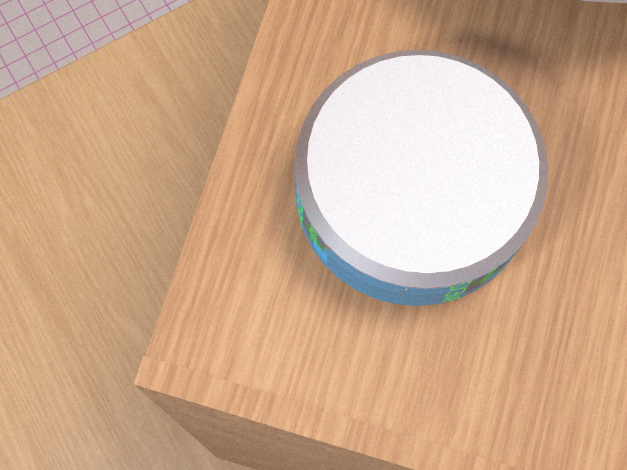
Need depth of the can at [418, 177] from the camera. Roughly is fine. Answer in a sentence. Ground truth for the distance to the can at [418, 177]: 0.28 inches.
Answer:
It looks closer to 13 inches, so I'd double-check that 0.28 inches.
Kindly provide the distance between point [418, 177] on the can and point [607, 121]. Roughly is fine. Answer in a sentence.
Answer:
It comes to 4 inches.
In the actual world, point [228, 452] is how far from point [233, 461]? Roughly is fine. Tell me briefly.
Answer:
Roughly 3 inches.
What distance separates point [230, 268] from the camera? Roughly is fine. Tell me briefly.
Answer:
14 inches from the camera.
